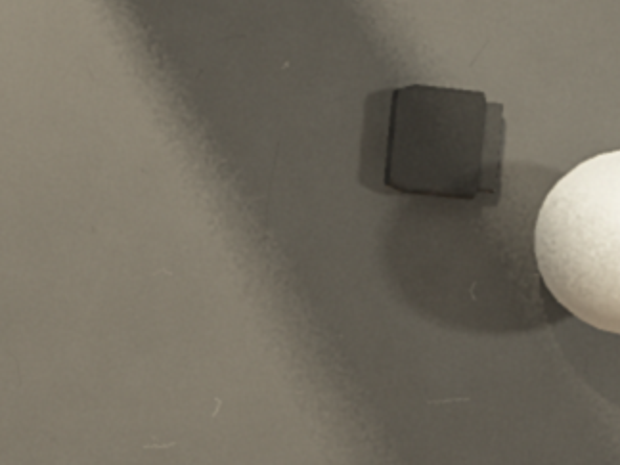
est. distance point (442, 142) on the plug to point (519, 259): 5 cm
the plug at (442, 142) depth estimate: 26 cm
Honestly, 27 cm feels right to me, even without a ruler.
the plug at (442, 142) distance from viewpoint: 26 cm
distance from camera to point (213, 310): 26 cm
